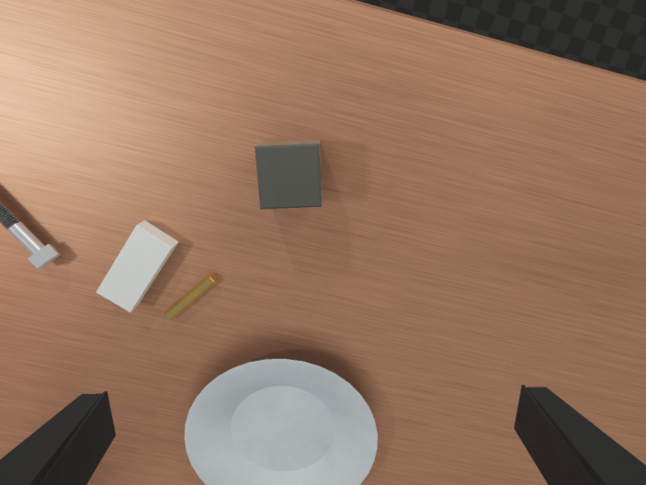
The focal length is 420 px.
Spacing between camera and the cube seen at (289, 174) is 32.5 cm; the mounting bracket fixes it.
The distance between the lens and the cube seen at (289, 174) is 32.5 cm.
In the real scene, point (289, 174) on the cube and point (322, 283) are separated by 12.7 cm, point to point.
